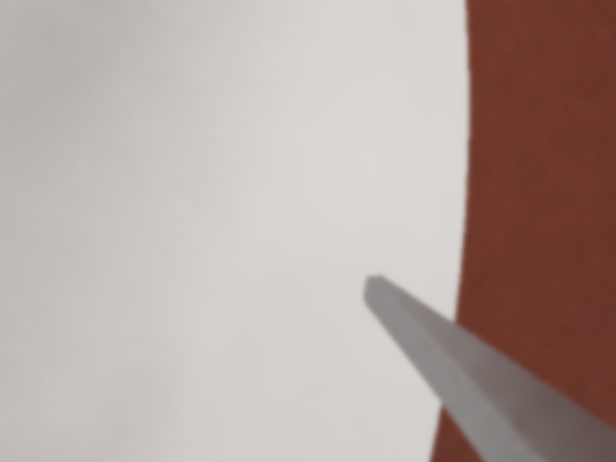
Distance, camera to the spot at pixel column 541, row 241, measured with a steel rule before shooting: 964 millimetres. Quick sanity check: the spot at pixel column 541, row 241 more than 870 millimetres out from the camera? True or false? true
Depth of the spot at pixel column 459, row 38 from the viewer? 168 millimetres
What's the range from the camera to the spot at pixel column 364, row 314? 189 millimetres
